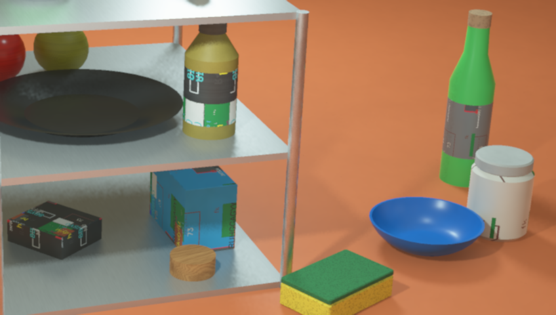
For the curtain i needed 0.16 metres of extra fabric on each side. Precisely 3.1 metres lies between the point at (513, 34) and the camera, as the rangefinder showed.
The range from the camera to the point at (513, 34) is 3.1 metres.
